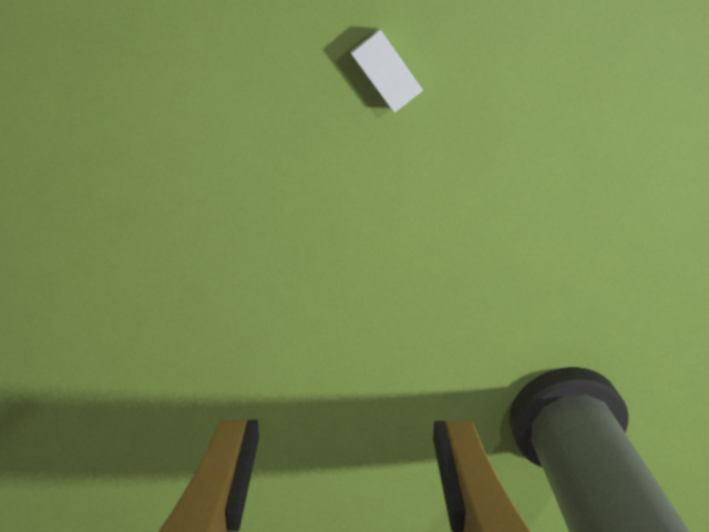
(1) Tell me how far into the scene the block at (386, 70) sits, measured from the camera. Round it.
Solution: Approximately 14 inches.
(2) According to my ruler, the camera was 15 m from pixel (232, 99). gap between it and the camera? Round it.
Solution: It looks closer to 15 inches, so I'd double-check that 15 m.
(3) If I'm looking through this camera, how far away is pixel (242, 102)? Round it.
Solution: Approximately 15 inches.
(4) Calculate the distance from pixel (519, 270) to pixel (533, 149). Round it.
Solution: Approximately 4 inches.
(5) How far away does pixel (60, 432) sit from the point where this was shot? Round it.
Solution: Approximately 19 inches.
